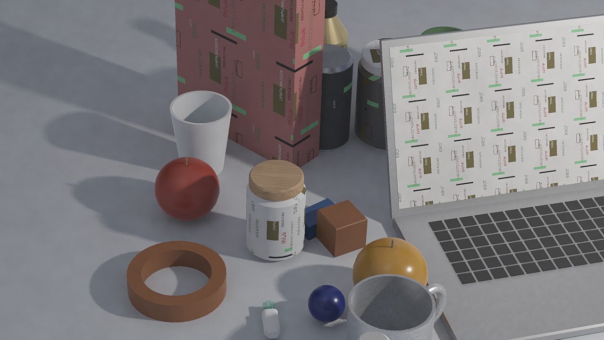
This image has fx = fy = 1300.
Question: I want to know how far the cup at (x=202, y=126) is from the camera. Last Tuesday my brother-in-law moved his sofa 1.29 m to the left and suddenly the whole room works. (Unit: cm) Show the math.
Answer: Physical size ≈ 6.6 cm
Edge pixels: (173, 127), (227, 135)
Size in the image = √((227 − 173)² + (135 − 127)²) = 55 px
Depth = focal length × physical size ÷ size in the image = 1300 × 6.6 ÷ 55 = 156.0 cm
